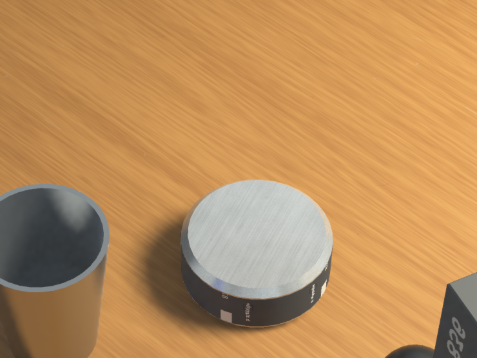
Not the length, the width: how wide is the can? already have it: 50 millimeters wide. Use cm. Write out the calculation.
Real size = 5.0 cm (from the question)
No estimate is needed, so the answer is 5.0 cm.
